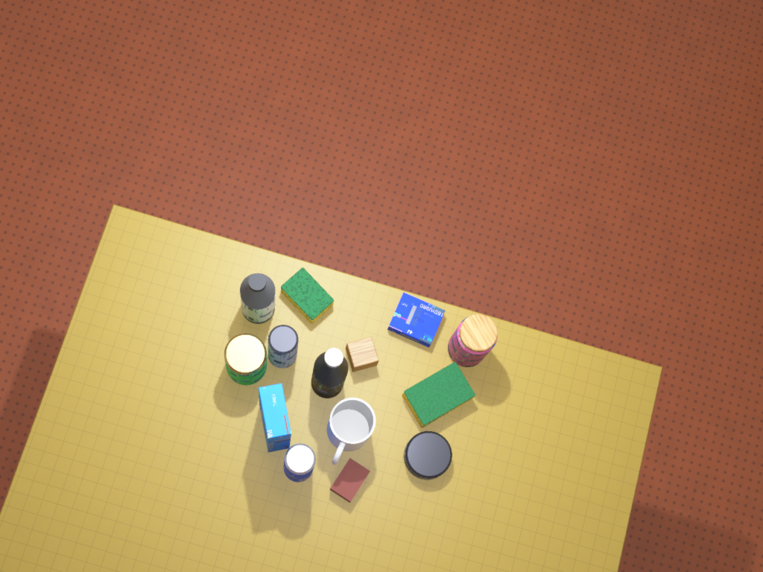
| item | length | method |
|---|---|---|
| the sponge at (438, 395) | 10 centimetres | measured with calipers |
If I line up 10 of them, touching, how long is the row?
100 centimetres

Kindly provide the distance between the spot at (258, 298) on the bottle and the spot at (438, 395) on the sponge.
32 centimetres

